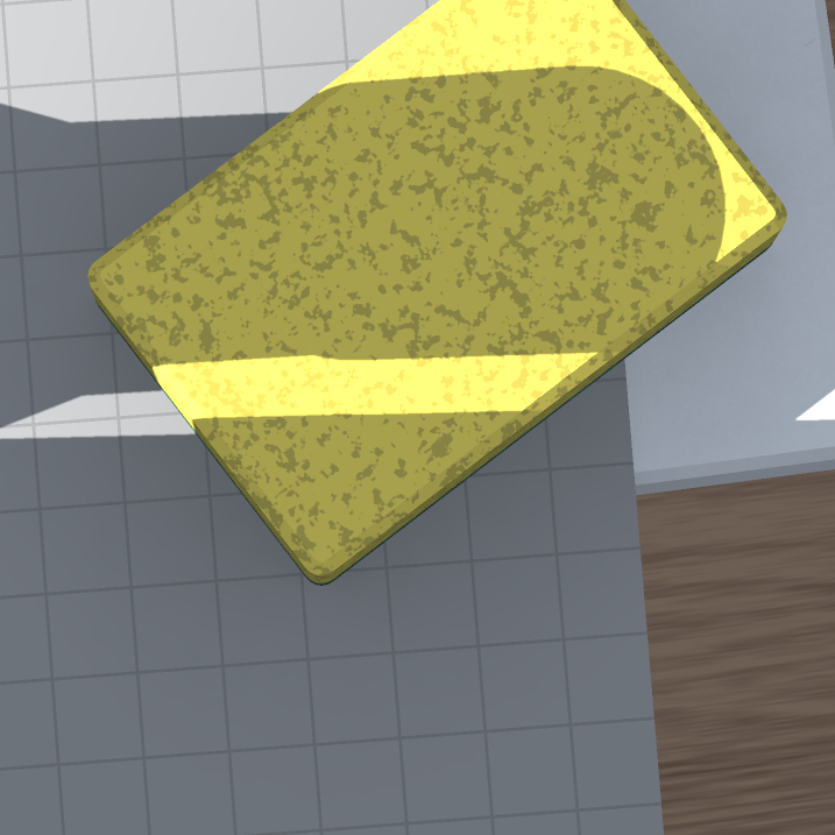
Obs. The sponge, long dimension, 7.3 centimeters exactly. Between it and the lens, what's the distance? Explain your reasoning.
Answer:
Physical span = 7.3 cm, as given
Edge pixels: (197, 434), (676, 68)
Span in the image = sqrt((676 - 197)^2 + (434 - 68)^2) = 603 px
Focal length: about 6060 px
Distance = focal length * physical span / span in the image = 6060 * 7.3 / 603 = 73.4 cm
